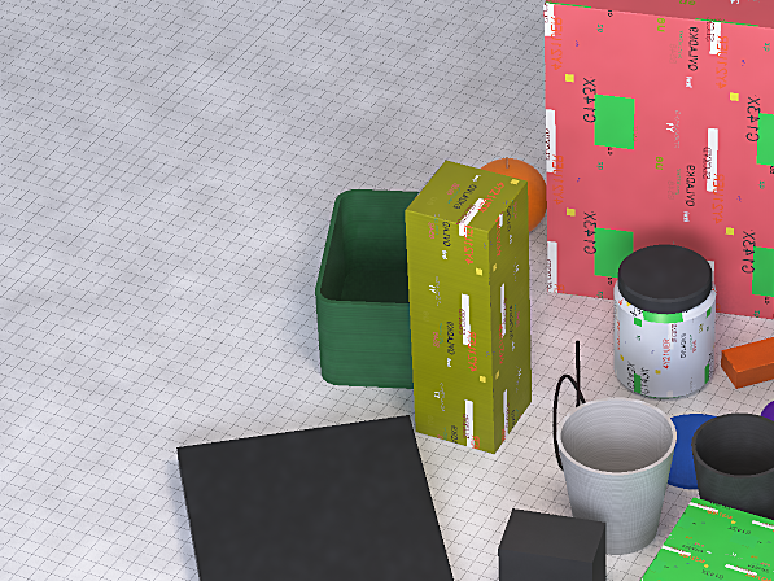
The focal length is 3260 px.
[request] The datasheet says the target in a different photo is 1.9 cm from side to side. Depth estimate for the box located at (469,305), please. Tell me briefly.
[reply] 248 cm from the camera.
